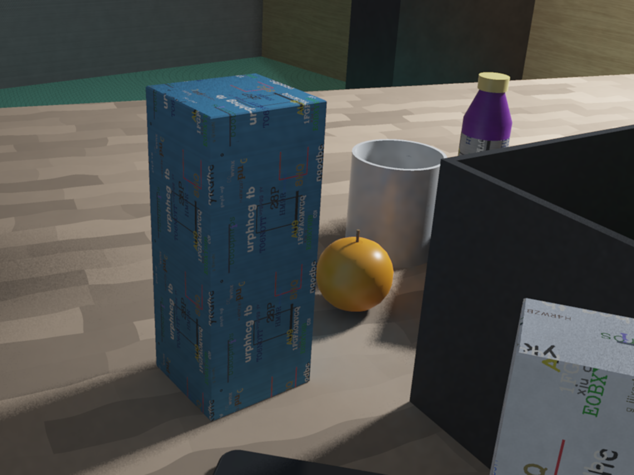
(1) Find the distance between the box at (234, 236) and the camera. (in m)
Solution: 0.436 metres or so.
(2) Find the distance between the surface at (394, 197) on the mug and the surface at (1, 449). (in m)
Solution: I get 0.364 metres.
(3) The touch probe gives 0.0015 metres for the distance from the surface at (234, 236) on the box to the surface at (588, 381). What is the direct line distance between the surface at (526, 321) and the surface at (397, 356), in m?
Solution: Somewhere around 0.313 metres.
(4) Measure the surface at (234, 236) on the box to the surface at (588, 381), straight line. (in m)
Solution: About 0.247 metres, going by the photo. Is 0.0015 metres a typo?
